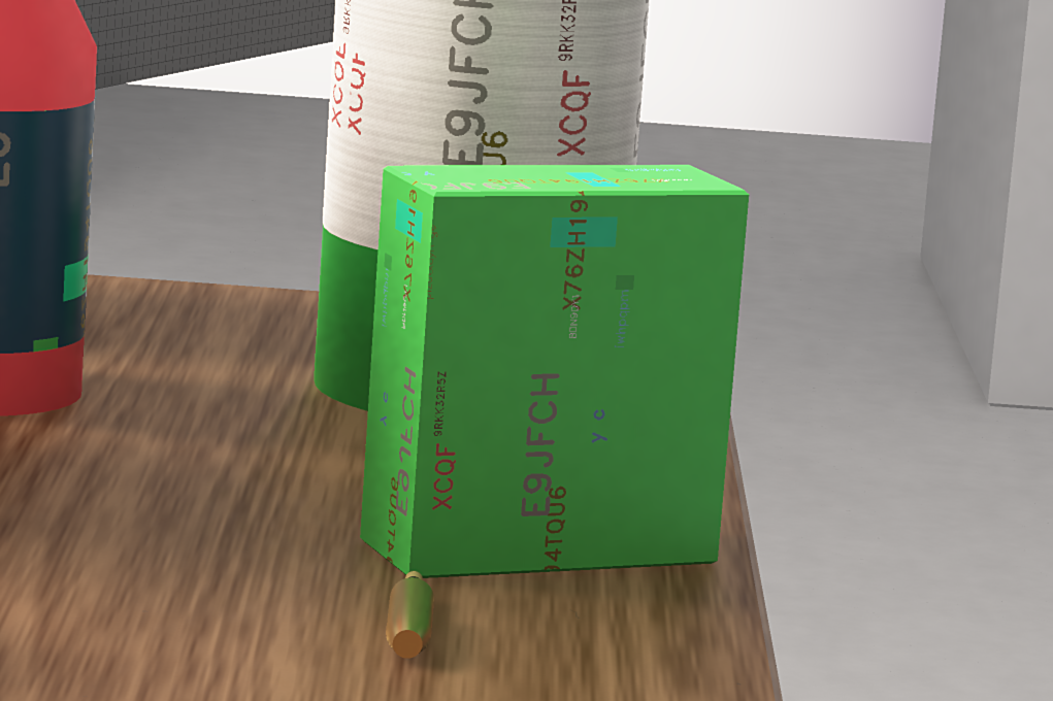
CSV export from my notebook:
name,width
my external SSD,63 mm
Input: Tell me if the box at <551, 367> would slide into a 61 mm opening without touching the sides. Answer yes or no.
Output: no
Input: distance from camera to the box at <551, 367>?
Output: 787 mm
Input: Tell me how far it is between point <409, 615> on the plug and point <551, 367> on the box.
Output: 77 mm
